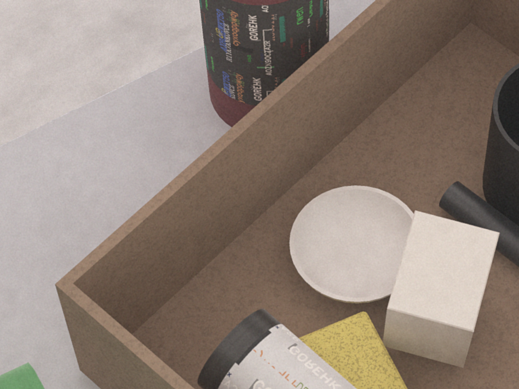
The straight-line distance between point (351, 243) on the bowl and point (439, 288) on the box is 13.6 centimeters.
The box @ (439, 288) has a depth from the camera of 106.9 centimeters.
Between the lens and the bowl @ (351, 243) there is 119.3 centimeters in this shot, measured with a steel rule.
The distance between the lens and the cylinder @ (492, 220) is 118 centimeters.
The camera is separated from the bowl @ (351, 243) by 119.3 centimeters.
